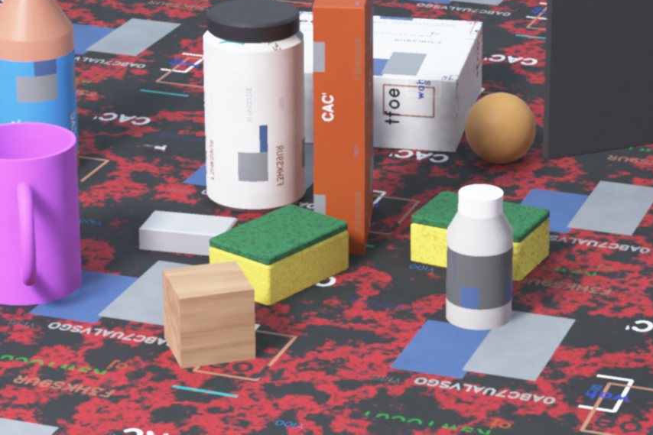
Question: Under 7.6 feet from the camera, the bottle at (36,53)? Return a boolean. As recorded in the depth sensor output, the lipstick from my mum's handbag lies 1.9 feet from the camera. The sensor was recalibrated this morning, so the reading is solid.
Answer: true

